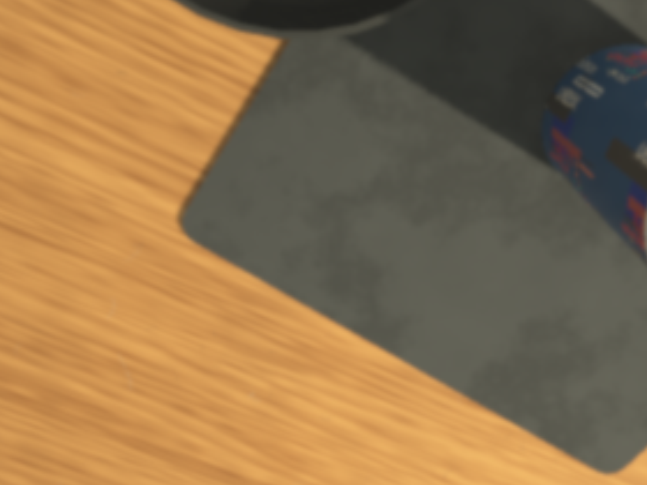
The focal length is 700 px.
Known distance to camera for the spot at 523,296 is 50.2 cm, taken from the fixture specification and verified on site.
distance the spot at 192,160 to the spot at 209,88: 4.9 cm.
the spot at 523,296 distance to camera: 50.2 cm.
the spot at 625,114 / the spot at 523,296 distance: 18.8 cm.
